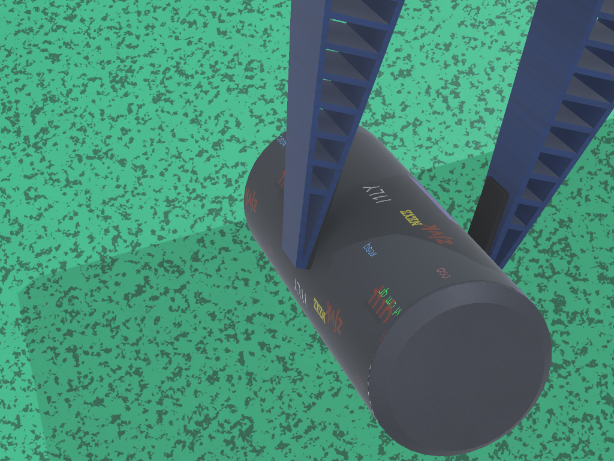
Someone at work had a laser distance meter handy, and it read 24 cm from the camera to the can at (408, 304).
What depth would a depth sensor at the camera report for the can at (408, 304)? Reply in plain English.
It's 24 cm, as stated.

